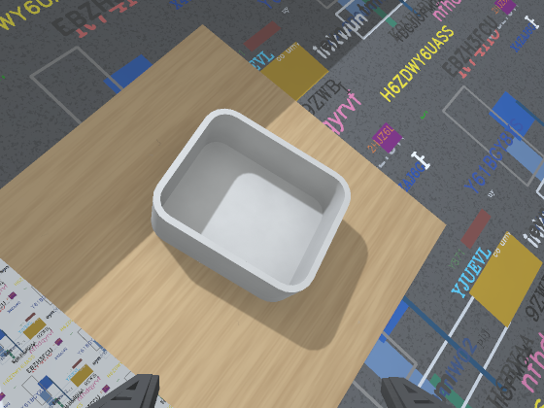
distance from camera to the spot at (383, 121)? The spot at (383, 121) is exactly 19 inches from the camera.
19 inches.
